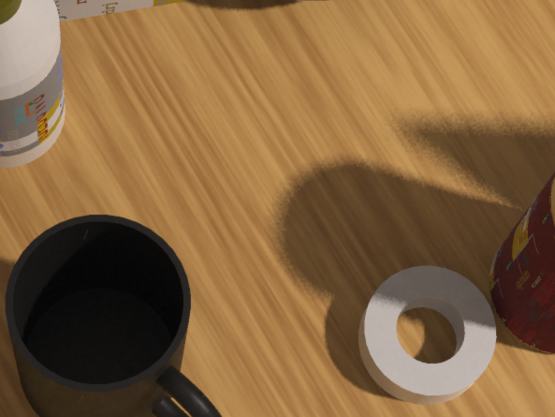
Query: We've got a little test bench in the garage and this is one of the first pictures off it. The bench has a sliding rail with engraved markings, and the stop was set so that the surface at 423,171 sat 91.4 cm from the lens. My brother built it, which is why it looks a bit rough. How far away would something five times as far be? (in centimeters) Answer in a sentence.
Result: That comes to 457 cm.
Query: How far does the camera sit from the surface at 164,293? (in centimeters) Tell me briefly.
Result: Depth: 82.1 cm.
